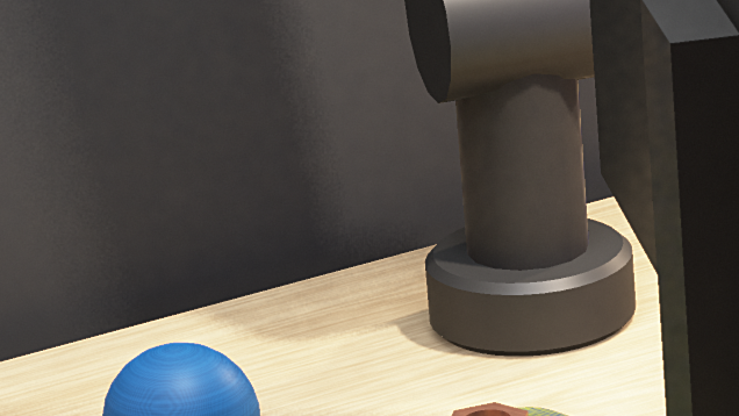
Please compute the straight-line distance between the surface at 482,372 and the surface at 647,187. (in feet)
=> 0.8 feet.
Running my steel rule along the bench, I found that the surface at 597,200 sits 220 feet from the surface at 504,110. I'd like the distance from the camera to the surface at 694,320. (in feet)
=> 5.9 feet.
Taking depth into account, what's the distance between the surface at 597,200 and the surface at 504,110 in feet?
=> It looks closer to 0.8 feet, so I'd double-check that 220 feet.
